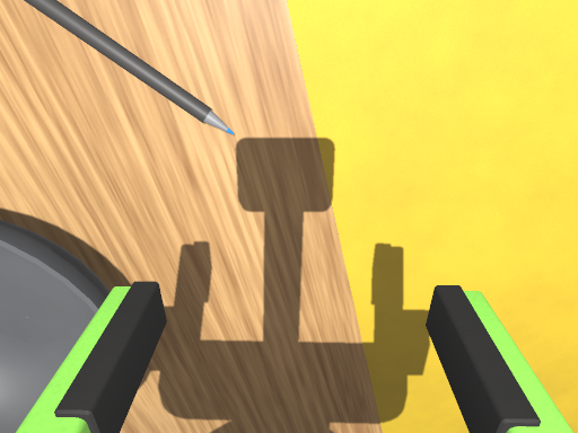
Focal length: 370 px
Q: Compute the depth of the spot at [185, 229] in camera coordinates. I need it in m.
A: approximately 0.197 metres
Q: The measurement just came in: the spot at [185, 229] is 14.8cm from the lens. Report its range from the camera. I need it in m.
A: 0.148 metres
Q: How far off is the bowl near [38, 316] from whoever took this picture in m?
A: approximately 0.167 metres
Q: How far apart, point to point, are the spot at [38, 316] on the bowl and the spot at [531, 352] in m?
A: approximately 0.226 metres
